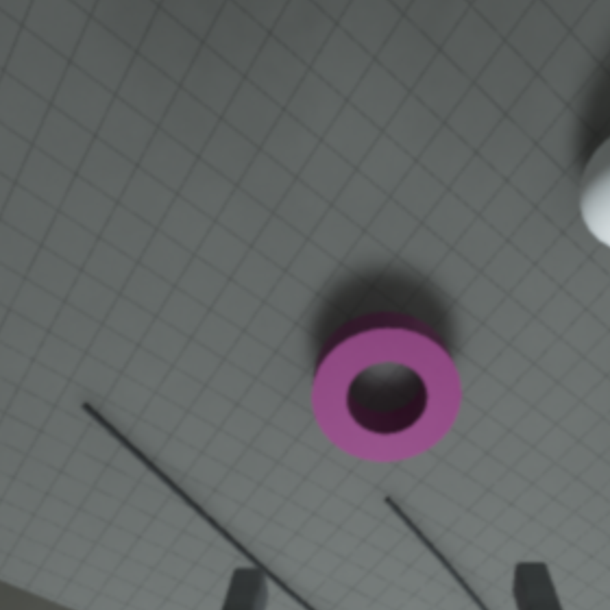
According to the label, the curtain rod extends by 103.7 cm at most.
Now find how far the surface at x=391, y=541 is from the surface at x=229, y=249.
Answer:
They're about 15.7 cm apart.
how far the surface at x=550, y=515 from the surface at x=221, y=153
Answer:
~21.4 cm
